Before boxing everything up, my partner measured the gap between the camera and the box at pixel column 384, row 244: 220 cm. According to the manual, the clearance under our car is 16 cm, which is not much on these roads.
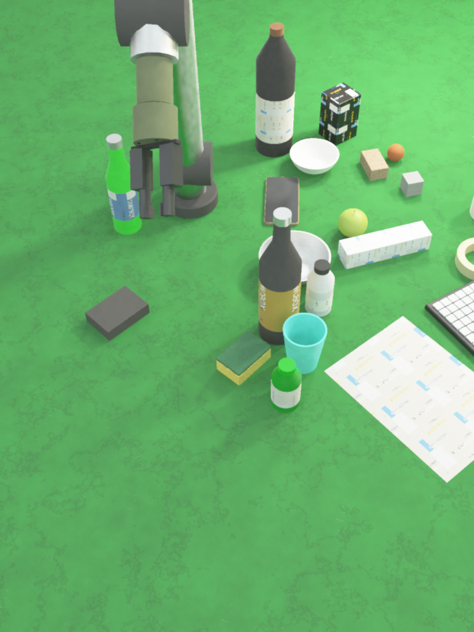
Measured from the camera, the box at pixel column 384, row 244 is 220 cm away.
